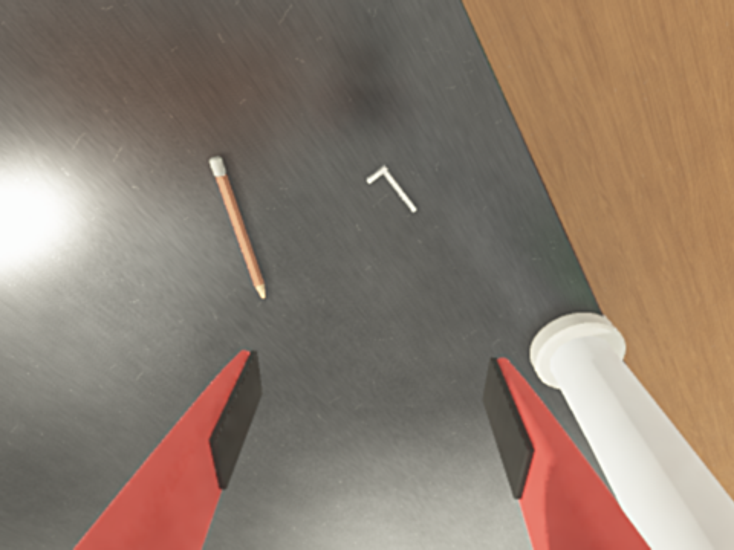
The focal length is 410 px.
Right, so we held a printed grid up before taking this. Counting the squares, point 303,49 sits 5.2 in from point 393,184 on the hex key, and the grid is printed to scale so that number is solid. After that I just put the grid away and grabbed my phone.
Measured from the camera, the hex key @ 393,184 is 14.7 in away.
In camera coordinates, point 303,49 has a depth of 12.8 in.
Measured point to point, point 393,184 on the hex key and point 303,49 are 5.2 in apart.
